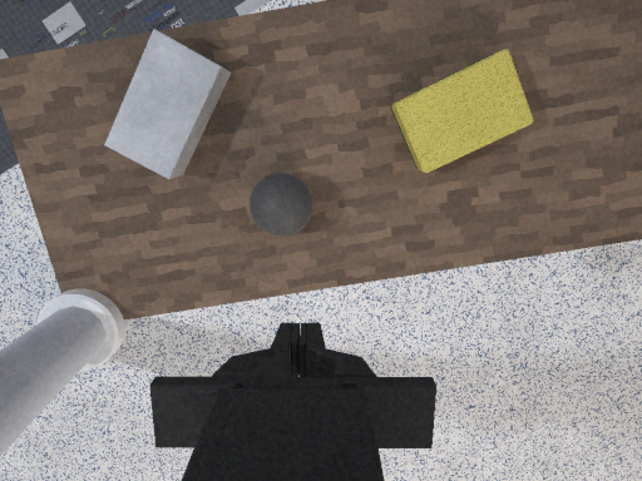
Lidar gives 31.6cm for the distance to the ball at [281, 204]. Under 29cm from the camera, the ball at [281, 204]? no
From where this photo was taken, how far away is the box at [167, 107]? 31.2cm
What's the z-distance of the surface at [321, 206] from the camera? 36.5cm
